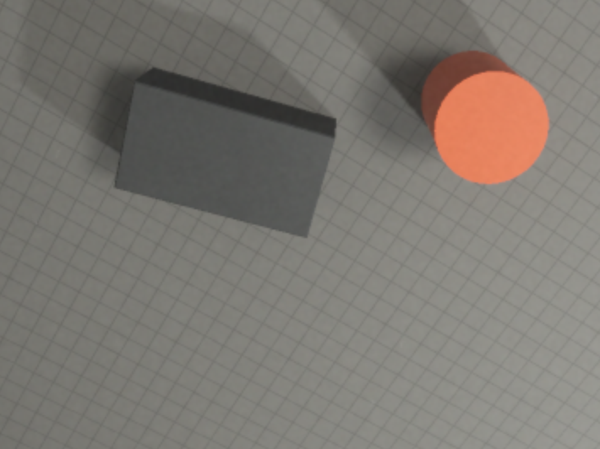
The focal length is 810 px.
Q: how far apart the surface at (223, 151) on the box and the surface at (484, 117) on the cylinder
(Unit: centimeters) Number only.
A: 12.2
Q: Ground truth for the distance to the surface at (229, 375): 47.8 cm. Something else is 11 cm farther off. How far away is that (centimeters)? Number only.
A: 58.8
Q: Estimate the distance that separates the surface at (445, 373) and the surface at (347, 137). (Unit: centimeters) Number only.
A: 15.3
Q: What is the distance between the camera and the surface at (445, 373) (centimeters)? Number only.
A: 47.1
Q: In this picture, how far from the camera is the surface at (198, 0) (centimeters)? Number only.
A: 40.8
